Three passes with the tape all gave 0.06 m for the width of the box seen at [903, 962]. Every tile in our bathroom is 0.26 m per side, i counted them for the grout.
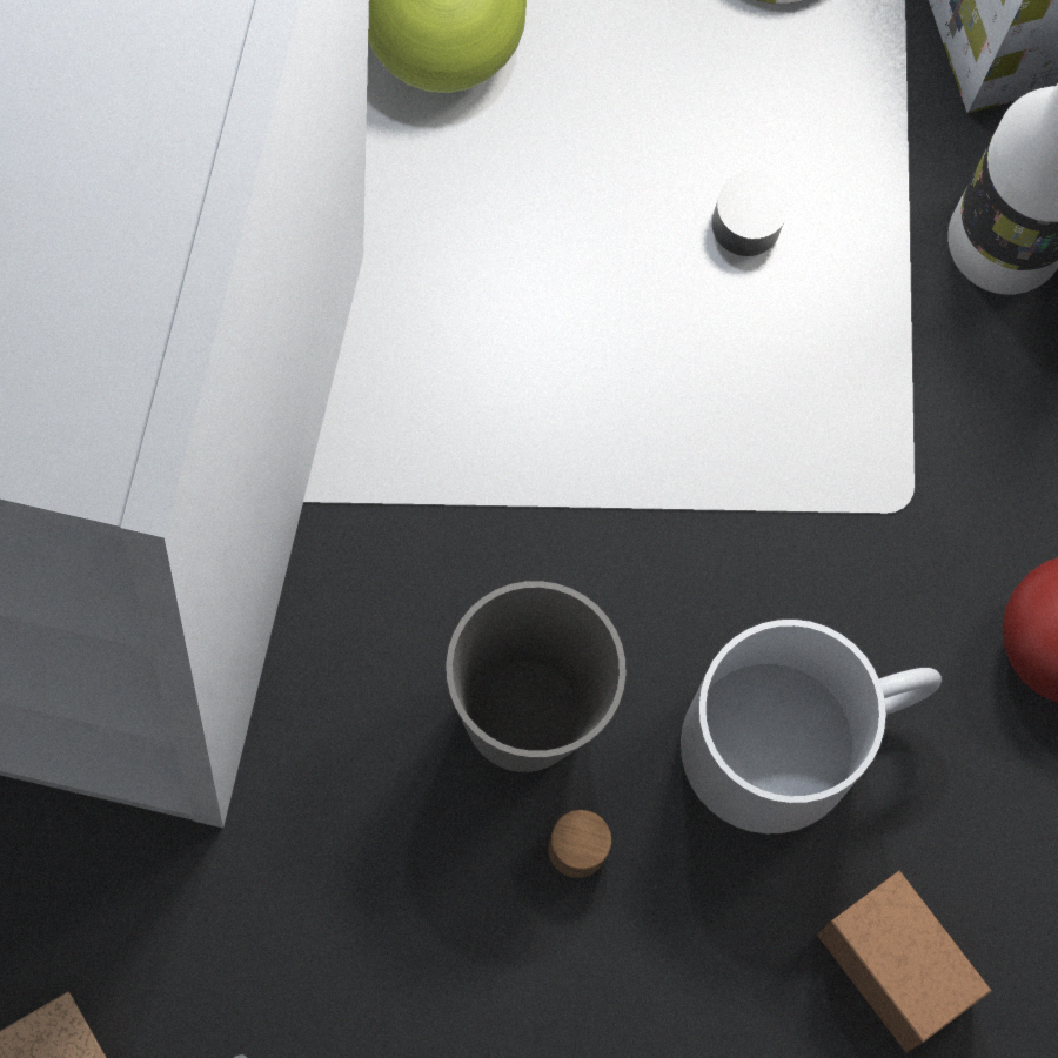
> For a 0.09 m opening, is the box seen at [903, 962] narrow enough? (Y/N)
Y
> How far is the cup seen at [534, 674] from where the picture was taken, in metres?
1.52
